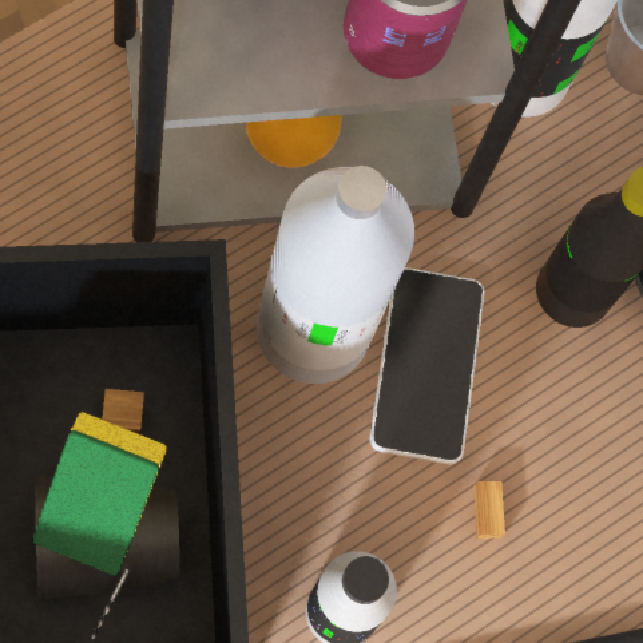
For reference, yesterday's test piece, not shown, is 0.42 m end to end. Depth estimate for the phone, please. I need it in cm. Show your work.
Real span ≈ 14.5 cm
Endpoints: (414, 457), (441, 275)
Span in the image = √((441 − 414)² + (457 − 275)²) = 184 px
Focal length ≈ 2050 px
Distance from the camera = focal length × real span / span in the image = 2050 × 14.5 / 184 = 161.5 cm
